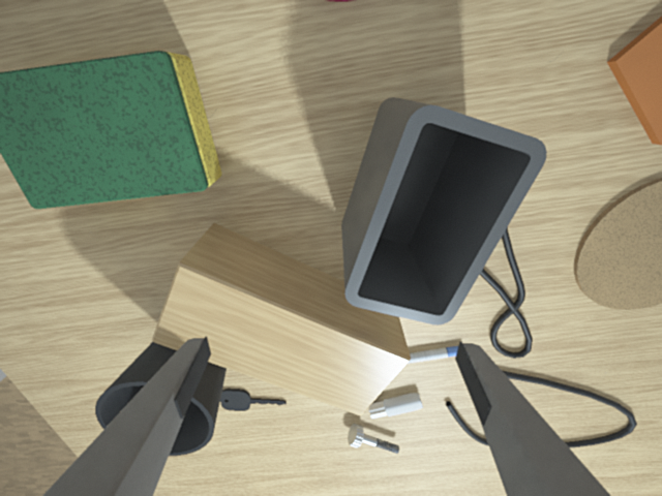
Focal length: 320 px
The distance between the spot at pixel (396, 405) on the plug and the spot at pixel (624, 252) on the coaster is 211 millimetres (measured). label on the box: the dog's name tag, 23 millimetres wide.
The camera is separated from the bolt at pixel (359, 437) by 299 millimetres.
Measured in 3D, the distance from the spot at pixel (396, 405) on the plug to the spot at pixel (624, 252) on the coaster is 211 millimetres.
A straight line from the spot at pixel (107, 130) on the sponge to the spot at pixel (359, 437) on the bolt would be 309 millimetres long.
